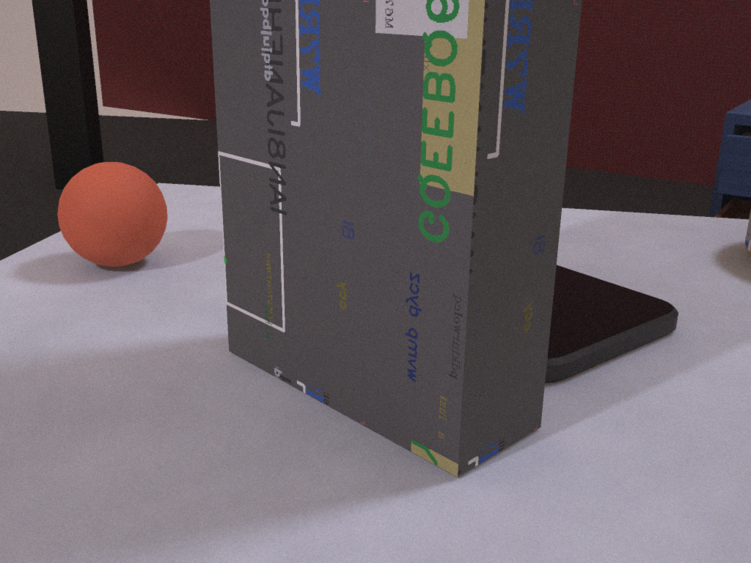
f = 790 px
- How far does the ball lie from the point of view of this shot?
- Looks like 30.6 cm.
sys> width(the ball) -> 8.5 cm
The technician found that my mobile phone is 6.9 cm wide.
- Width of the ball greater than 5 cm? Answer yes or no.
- Yes.
